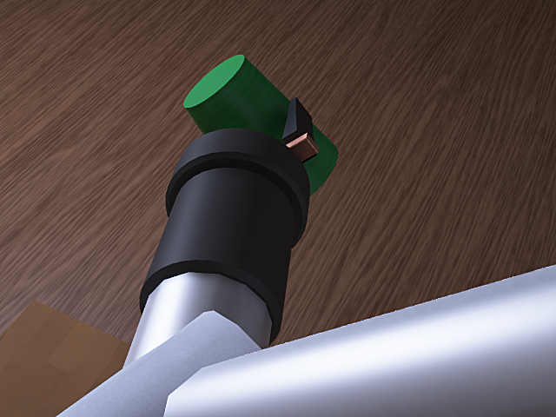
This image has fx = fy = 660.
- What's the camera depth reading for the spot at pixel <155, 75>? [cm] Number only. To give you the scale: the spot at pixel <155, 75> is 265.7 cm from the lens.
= 265.7
